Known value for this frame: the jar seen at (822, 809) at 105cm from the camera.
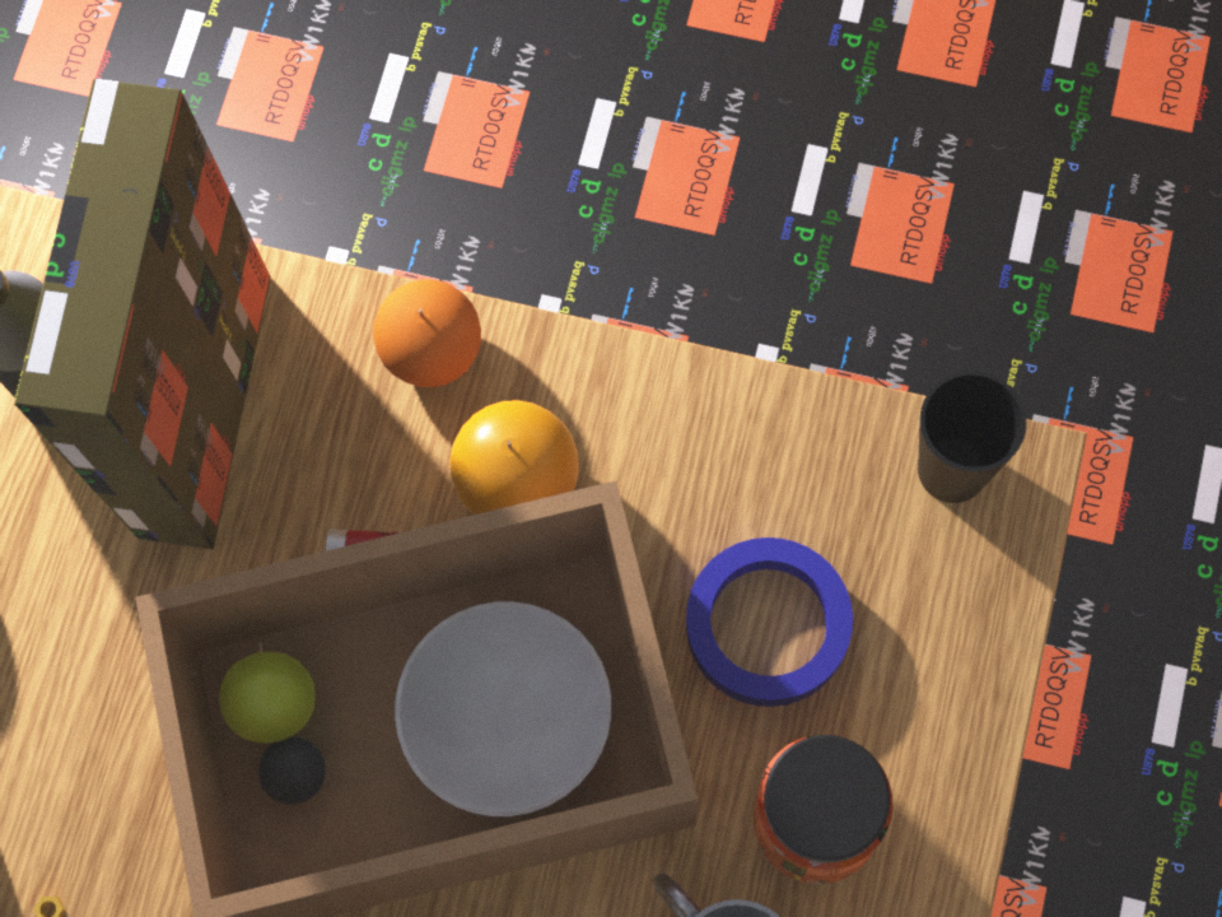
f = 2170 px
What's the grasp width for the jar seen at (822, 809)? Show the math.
Distance: about 105.0 cm (your figure)
Edges: (758, 788), (886, 831)
Size in pixels = sqrt((886 - 758)^2 + (831 - 788)^2) = 135 px
Actual size = distance * size in pixels / focal length = 105.0 * 135 / 2170 = 6.5 cm
